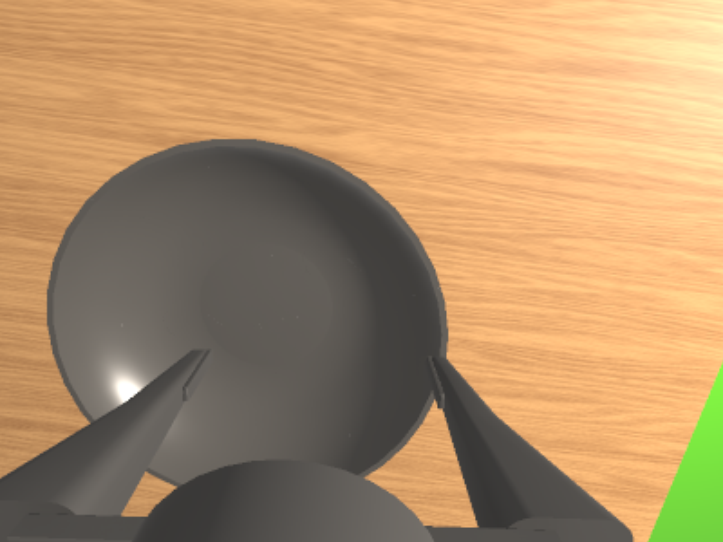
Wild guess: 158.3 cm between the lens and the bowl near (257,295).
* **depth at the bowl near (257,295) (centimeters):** 22.1
